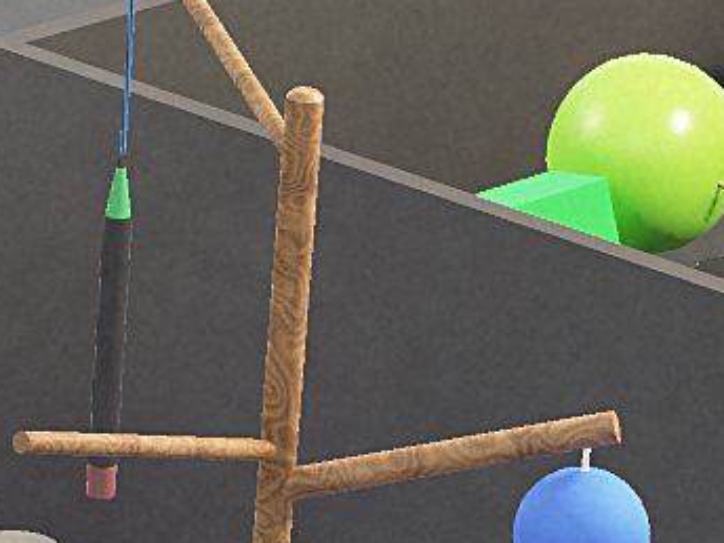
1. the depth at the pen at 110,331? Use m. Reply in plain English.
Approximately 1.8 m.
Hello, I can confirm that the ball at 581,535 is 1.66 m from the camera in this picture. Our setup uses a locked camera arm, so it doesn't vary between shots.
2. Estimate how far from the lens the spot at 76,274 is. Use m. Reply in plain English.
Depth: 2.2 m.
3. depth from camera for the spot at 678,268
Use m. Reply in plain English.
The depth is 2.02 m.
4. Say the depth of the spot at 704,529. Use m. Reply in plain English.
The depth is 2.03 m.
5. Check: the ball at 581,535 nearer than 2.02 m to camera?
yes
